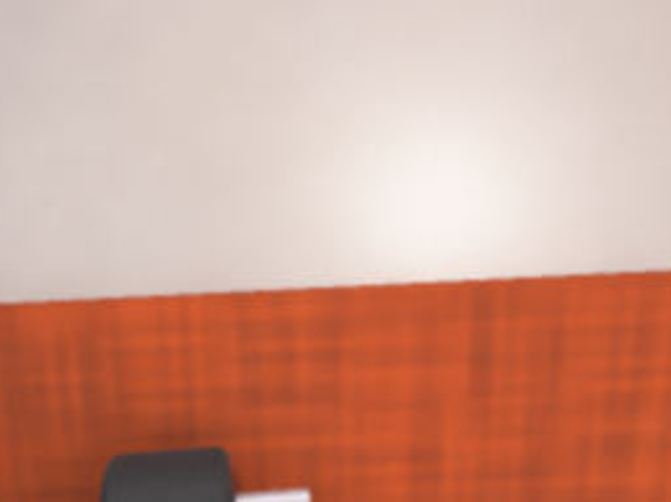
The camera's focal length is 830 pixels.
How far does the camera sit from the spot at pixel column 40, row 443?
Roughly 0.168 m.
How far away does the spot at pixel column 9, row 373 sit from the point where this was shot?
I'd say 0.164 m.
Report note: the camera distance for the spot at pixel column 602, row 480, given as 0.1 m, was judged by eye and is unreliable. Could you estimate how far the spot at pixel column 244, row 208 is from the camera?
0.17 m, roughly.
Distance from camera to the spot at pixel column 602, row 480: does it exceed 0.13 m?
yes
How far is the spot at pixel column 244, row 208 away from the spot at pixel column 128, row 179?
Roughly 0.024 m.
